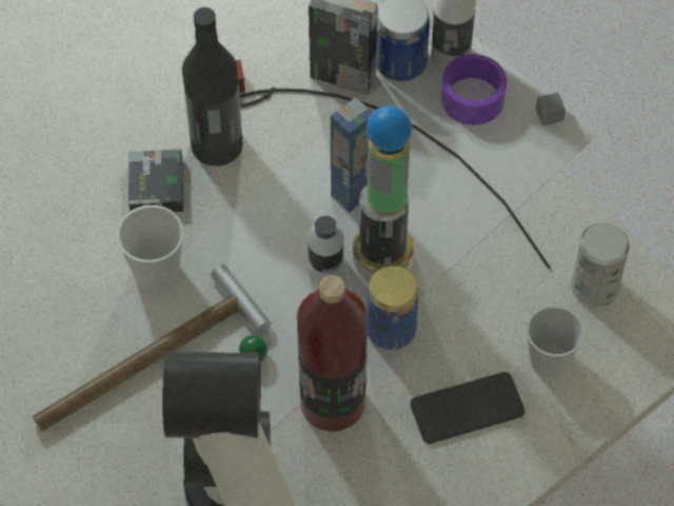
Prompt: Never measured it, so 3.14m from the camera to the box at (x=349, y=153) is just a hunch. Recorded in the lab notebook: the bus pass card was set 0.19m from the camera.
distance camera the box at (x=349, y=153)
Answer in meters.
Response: 2.62

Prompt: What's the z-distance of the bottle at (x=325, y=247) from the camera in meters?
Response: 2.63

